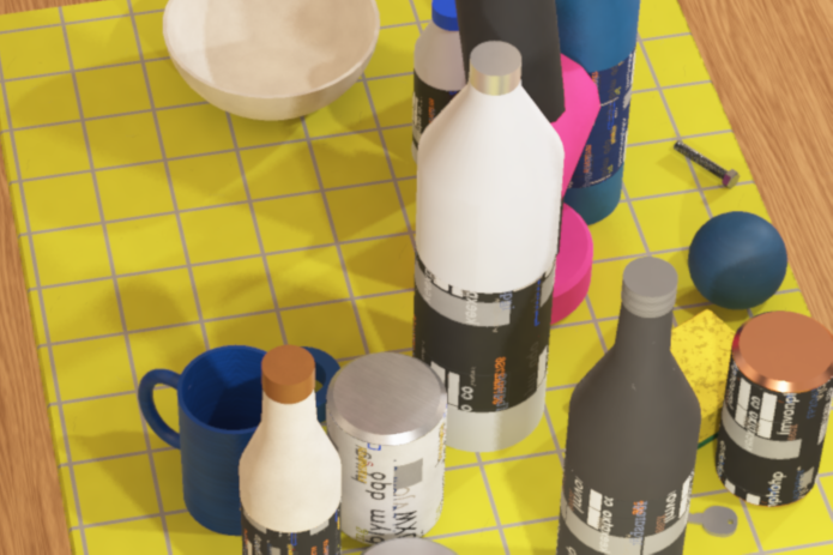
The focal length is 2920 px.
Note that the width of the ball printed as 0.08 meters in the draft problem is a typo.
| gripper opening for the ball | 0.07 meters |
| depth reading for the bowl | 2.17 meters |
